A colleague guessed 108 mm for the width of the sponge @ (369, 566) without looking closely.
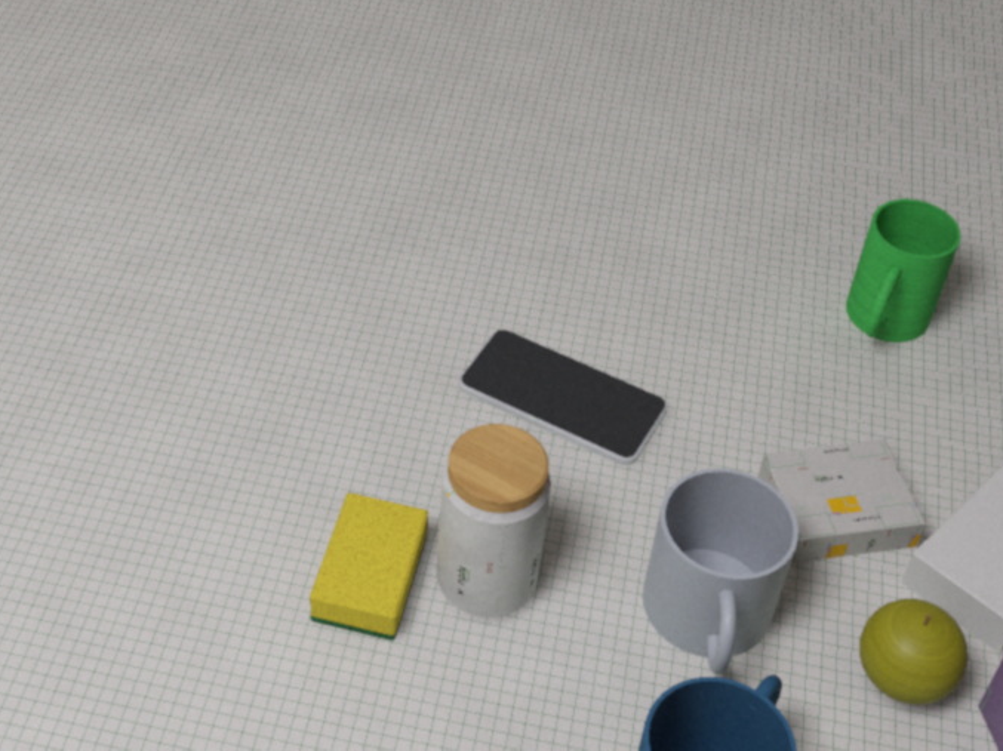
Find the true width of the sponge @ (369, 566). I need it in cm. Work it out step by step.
Depth ≈ 110.0 cm
Opposite edges: (326, 552), (412, 579)
Apparent span = √((412 - 326)² + (579 - 552)²) = 90 px
Focal length ≈ 1630 px
Real span = depth × apparent span / focal length = 110.0 × 90 / 1630 = 6.1 cm
